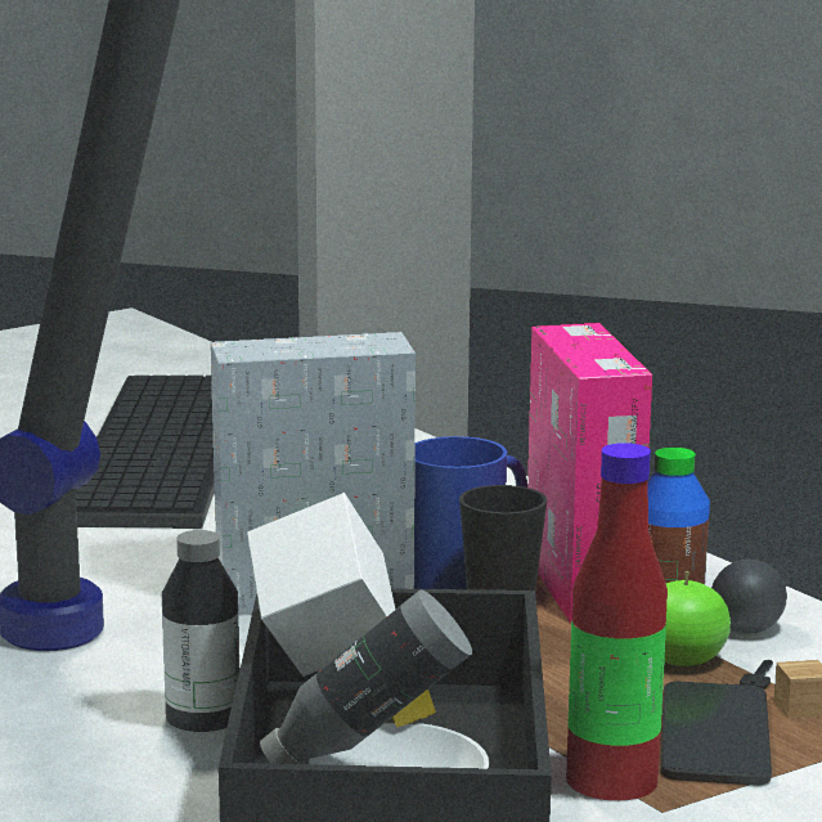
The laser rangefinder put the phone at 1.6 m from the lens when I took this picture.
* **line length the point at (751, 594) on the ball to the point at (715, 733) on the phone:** 0.2 m
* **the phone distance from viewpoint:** 1.6 m
